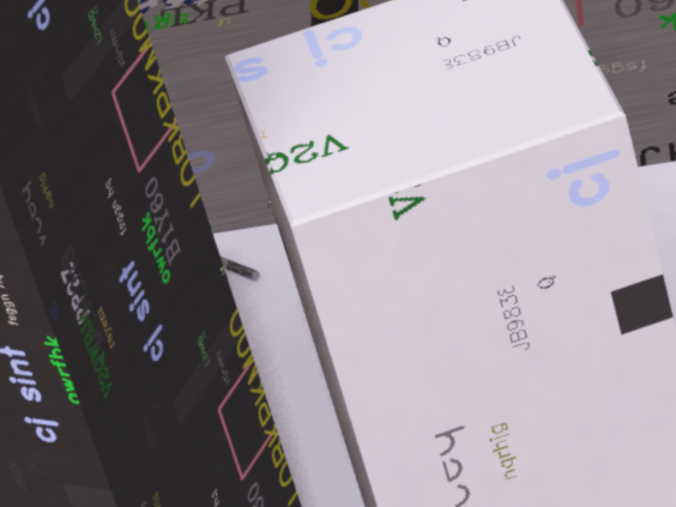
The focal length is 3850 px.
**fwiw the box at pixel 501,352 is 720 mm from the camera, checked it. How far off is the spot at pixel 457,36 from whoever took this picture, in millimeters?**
728

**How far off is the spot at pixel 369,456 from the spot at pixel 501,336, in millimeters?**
35

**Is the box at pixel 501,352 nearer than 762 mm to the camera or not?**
yes

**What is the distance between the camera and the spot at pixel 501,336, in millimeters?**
718

